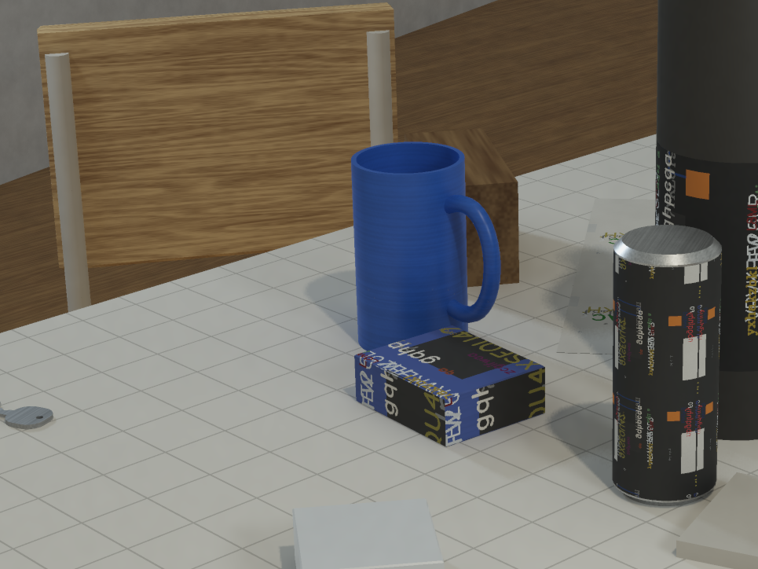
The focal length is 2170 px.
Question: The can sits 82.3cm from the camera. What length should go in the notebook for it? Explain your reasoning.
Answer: Depth = 82.3 cm (given)
Edges: (664, 505), (668, 225)
Apparent span = sqrt((668 - 664)^2 + (505 - 225)^2) = 280 px
Real span = depth * apparent span / focal length = 82.3 * 280 / 2170 = 10.6 cm
